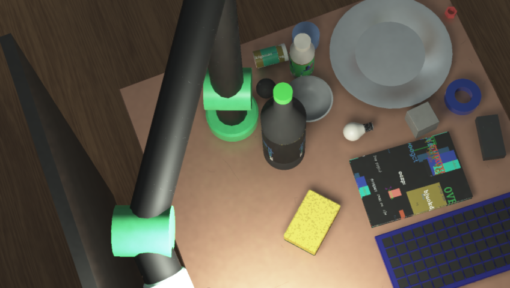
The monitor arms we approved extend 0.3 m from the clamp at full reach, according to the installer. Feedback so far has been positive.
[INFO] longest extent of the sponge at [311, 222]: 0.1 m
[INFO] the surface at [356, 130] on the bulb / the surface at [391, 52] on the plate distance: 0.2 m
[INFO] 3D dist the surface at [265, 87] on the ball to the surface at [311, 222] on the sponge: 0.3 m
